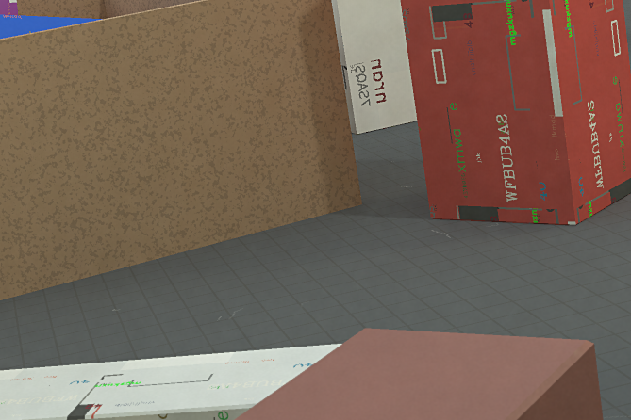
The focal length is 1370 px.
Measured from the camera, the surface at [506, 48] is 61.6 centimetres away.
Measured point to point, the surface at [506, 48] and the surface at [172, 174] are 17.5 centimetres apart.
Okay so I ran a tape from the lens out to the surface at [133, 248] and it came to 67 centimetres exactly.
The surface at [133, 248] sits 67 centimetres from the camera.
